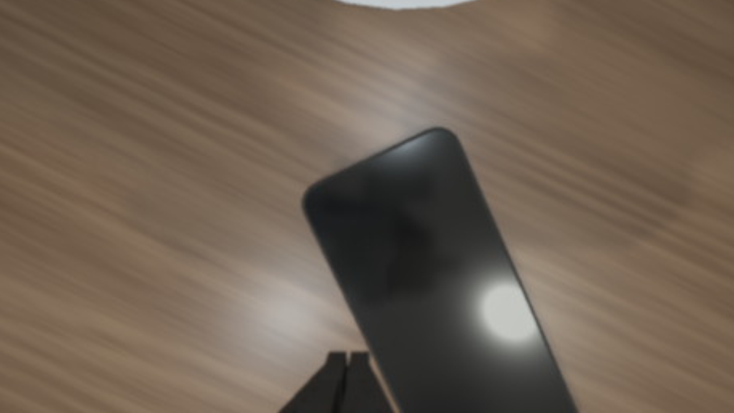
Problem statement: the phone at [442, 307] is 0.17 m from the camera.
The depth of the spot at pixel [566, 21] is 0.168 m.
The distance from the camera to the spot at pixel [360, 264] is 0.172 m.
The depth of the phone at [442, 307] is 0.17 m.
